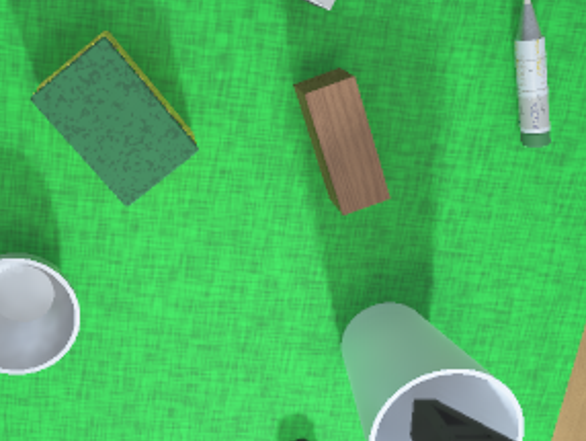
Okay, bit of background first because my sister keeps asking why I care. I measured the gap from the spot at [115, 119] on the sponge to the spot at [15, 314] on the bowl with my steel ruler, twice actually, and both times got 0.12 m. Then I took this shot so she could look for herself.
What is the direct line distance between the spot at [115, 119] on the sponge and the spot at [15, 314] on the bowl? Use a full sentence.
The Euclidean distance from the spot at [115, 119] on the sponge to the spot at [15, 314] on the bowl measures 0.12 m.
